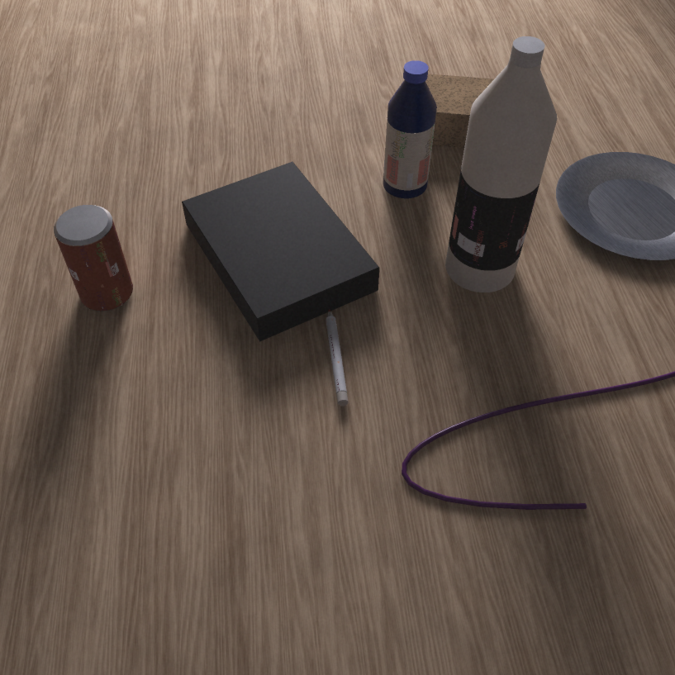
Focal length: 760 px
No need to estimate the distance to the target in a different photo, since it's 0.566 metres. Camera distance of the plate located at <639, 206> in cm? 103.4
